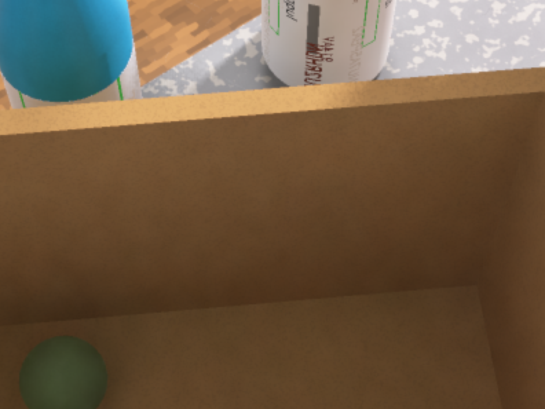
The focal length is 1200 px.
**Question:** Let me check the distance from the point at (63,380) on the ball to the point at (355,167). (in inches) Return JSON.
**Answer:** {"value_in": 6.4}

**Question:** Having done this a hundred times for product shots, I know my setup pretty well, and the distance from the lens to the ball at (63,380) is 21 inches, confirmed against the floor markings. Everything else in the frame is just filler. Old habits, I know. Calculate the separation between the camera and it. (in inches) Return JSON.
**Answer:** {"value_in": 21}

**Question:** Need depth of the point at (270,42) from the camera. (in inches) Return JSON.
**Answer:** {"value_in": 25.1}

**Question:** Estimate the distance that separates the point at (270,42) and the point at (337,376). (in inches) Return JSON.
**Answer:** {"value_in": 7.2}

